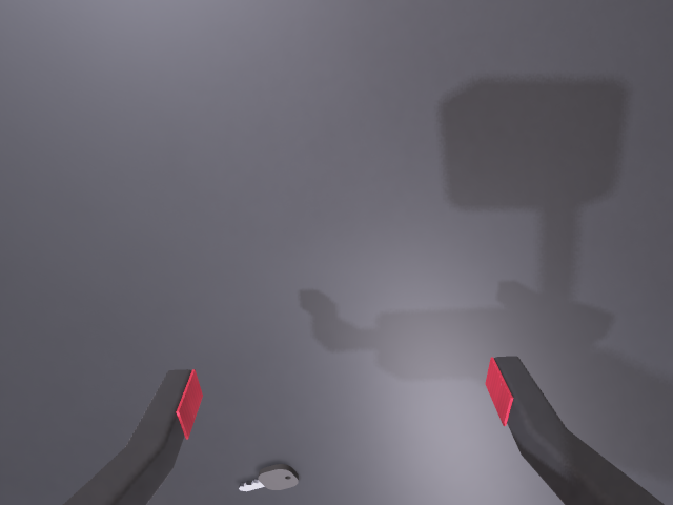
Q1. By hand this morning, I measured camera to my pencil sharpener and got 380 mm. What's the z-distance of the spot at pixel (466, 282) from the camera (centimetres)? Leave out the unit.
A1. 19.1

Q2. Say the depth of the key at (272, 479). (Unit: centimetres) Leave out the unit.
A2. 27.5

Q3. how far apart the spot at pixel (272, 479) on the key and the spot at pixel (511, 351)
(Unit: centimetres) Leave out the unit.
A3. 18.2

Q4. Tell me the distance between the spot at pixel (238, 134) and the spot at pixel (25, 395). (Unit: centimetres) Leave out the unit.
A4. 20.3

